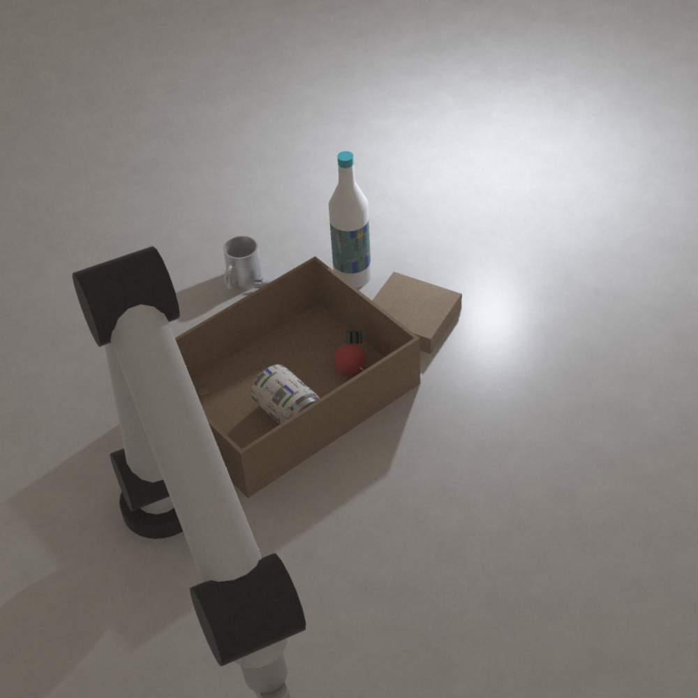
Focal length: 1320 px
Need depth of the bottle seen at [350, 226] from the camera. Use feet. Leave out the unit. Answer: 8.3
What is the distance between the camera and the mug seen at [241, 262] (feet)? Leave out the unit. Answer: 8.5
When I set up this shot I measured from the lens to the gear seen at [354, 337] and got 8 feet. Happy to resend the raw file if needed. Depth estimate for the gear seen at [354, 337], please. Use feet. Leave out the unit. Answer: 8
